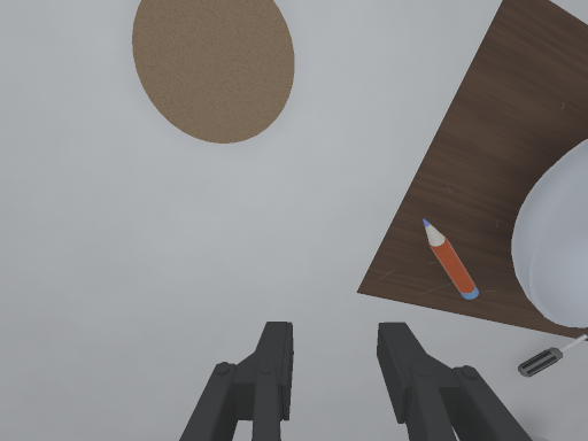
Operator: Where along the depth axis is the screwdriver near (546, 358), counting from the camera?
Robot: approximately 13 in
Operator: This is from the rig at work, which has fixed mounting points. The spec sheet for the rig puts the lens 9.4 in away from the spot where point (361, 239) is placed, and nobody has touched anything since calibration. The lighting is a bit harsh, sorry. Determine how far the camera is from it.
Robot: 9.4 in
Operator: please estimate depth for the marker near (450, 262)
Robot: approximately 9.6 in
